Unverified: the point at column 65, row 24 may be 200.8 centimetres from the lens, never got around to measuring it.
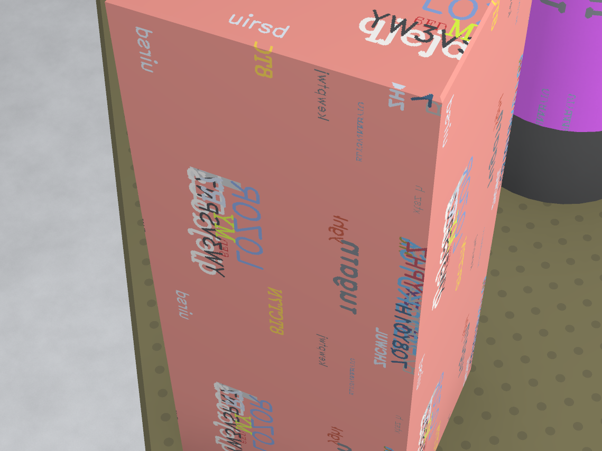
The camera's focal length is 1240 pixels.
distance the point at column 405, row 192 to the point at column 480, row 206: 6.9 centimetres
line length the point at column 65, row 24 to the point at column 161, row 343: 127.6 centimetres
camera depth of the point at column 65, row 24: 164.9 centimetres
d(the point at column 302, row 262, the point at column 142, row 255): 17.4 centimetres
